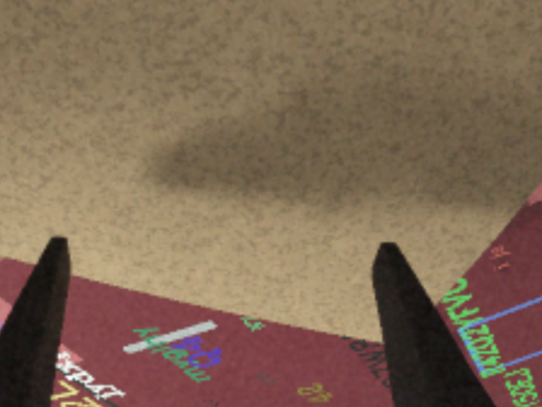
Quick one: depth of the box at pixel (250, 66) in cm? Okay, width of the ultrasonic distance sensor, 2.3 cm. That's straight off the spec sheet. 14.5 cm
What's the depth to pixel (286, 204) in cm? 17.8 cm
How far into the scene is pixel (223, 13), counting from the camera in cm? 13.5 cm
